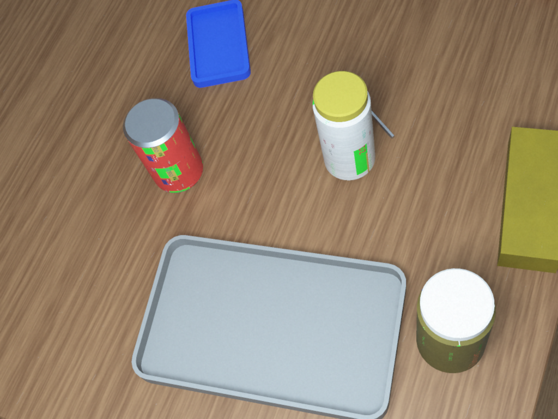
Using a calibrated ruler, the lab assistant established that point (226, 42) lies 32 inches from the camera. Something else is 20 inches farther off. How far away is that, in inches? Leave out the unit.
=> 52
